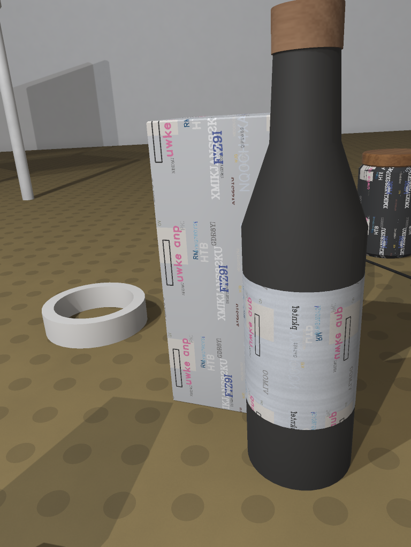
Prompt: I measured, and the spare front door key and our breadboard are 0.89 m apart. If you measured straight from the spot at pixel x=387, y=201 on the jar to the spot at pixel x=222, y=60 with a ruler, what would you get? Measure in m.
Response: 2.377 m.

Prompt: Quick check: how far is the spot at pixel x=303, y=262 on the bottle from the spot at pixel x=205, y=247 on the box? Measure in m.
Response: 0.085 m.

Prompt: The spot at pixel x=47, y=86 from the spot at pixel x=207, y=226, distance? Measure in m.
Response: 2.892 m.

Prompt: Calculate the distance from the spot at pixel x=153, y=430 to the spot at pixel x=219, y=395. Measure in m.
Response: 0.049 m.

